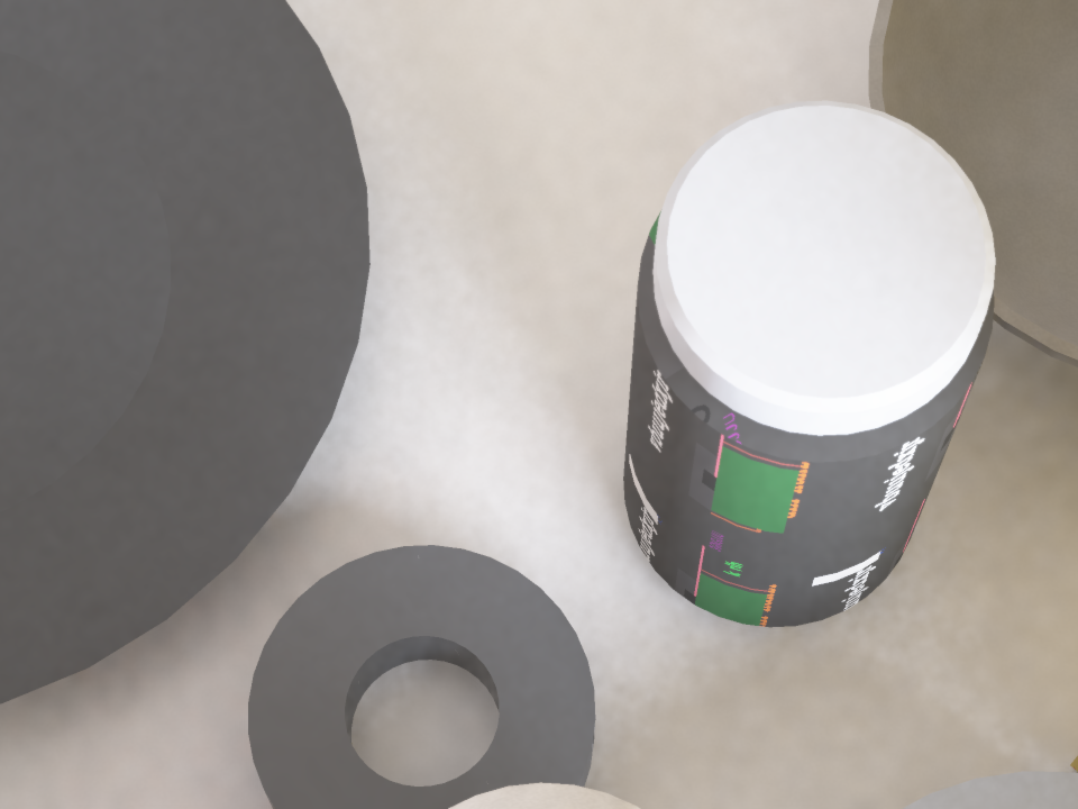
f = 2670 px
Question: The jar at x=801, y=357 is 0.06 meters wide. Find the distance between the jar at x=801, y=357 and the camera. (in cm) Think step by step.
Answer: True size = 6.0 cm (your figure)
Edges: (632, 351), (976, 377)
Size in pixels = sqrt((976 - 632)^2 + (377 - 351)^2) = 345 px
Depth = focal length * true size / size in pixels = 2670 * 6.0 / 345 = 46.4 cm
